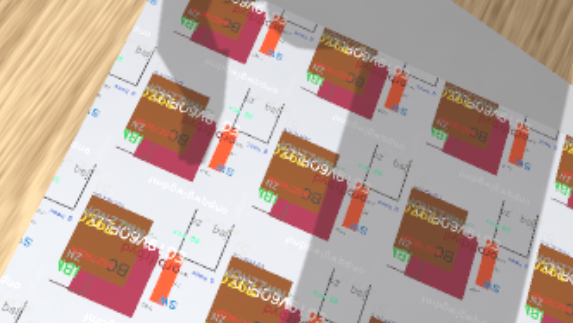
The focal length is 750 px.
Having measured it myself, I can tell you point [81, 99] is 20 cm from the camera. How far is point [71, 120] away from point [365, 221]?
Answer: 8.4 cm.
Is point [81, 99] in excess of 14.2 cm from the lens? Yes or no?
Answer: Yes.
